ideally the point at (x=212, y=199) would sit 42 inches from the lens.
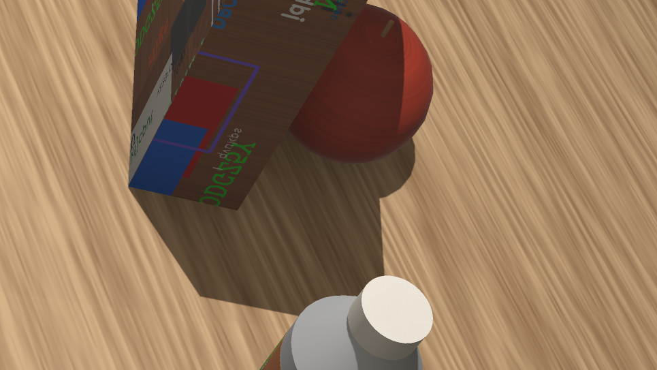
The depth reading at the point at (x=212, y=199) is 30 inches.
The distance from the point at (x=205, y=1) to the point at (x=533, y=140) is 10 inches.
